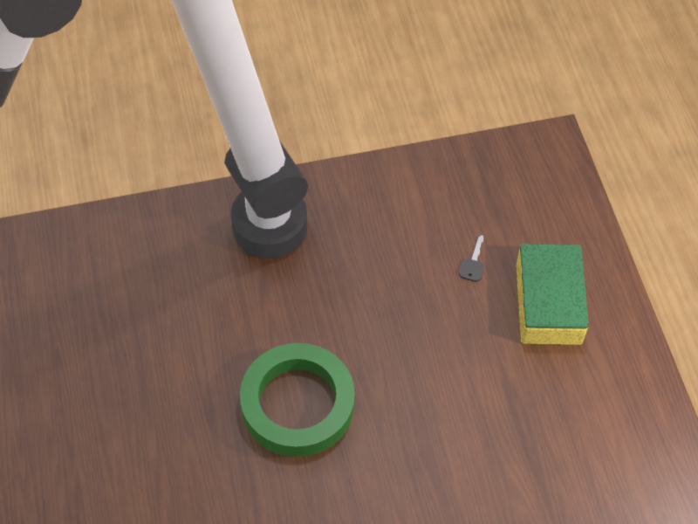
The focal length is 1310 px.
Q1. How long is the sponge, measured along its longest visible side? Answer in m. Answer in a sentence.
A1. It measures roughly 0.1 m.

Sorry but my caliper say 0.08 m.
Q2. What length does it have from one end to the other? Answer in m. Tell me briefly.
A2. 0.08 m.

